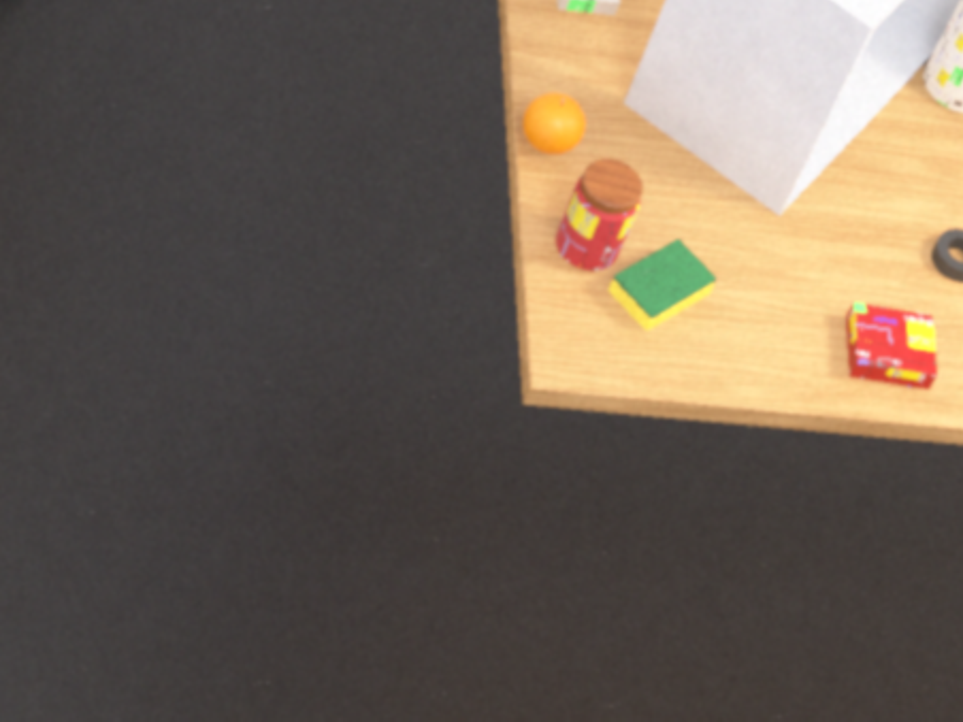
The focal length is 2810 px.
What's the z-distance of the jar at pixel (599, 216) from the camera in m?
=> 2.69 metres.
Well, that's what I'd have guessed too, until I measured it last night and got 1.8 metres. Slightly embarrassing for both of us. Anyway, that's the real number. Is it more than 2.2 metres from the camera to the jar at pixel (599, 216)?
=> No.
